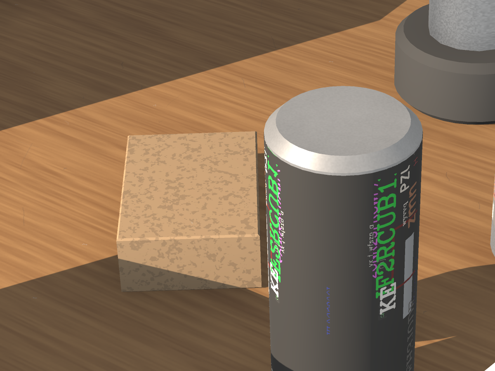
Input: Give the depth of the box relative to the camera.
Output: About 63.9 centimetres.
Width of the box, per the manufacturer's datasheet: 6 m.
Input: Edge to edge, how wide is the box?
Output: 6 m can't be right. It looks like about 6 centimetres.
